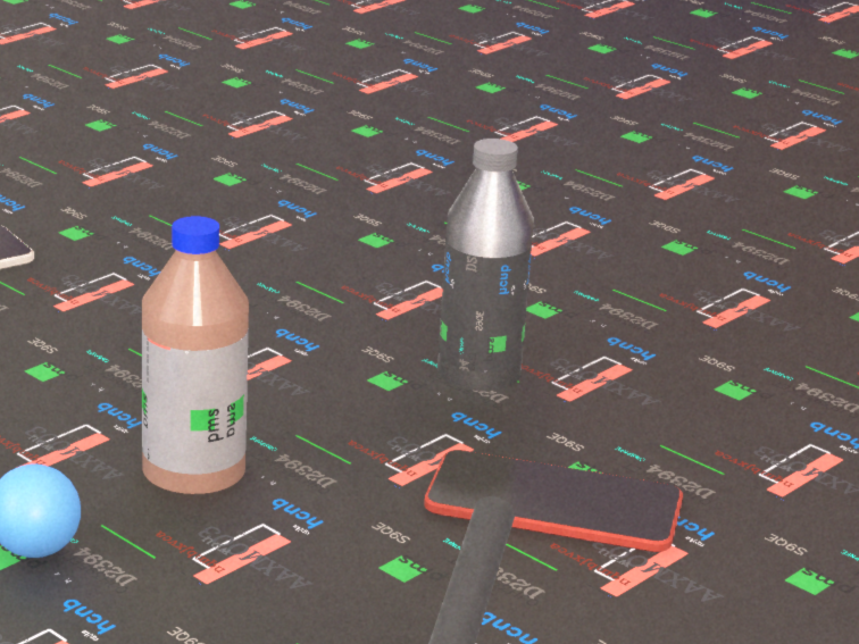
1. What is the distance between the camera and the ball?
1.3 m
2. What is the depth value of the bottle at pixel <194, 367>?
1.37 m
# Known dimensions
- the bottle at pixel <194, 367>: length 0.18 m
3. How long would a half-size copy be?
0.09 m
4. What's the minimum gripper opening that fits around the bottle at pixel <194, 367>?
0.07 m
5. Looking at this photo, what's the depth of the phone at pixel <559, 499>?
1.36 m
